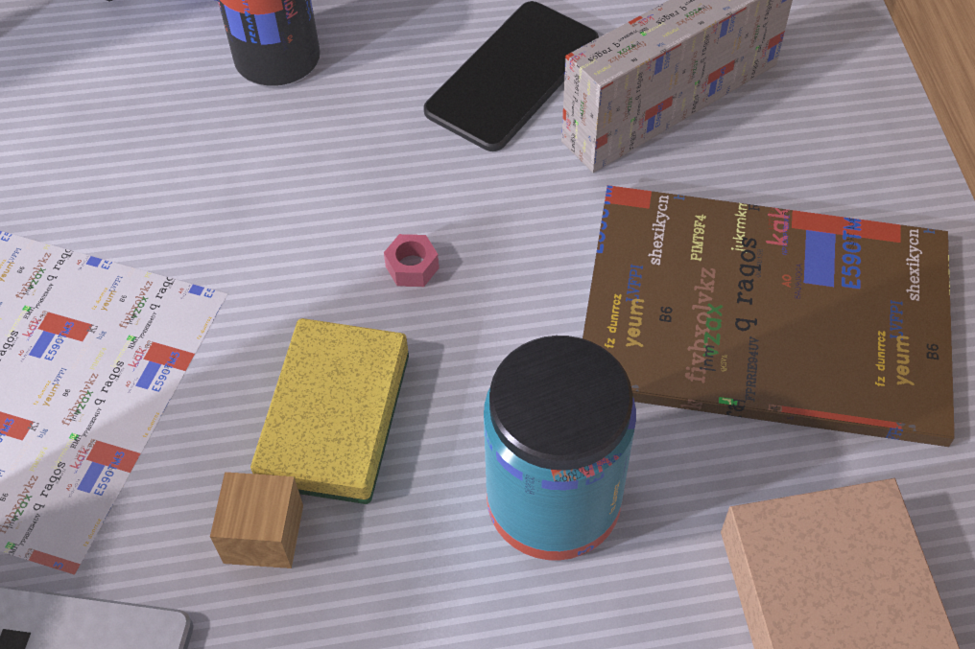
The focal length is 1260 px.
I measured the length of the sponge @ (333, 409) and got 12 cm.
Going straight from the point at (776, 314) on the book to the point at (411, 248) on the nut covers 26.9 cm.
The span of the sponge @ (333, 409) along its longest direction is 12 cm.
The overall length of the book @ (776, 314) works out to 25.8 cm.
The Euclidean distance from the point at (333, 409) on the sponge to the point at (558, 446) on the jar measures 20.1 cm.
